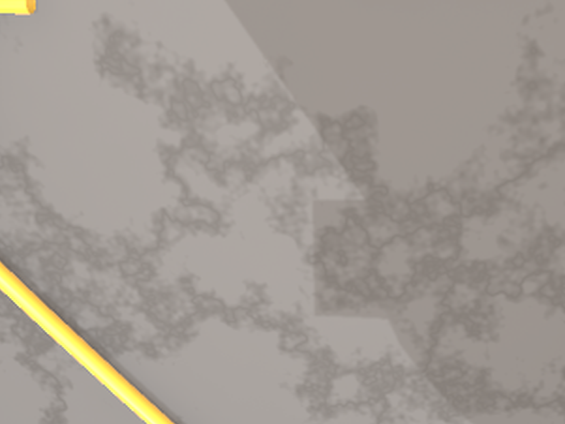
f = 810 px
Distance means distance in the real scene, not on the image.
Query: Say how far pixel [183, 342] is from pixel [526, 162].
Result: My estimate is 13.4 cm.
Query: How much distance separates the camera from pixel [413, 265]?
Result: That's 26.1 cm.
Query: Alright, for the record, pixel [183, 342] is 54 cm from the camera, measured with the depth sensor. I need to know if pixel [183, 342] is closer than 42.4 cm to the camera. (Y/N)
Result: N
